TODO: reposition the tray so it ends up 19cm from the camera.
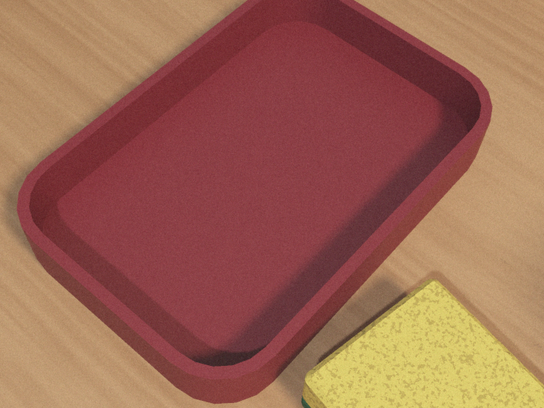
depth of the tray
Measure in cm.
31.4cm

